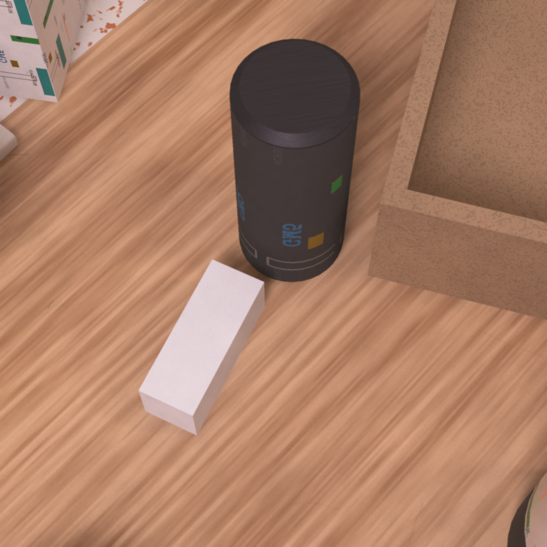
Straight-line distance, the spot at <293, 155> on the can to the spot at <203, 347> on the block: 4.4 inches.
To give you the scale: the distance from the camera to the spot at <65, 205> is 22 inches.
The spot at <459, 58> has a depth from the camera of 23.3 inches.
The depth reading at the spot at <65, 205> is 22 inches.
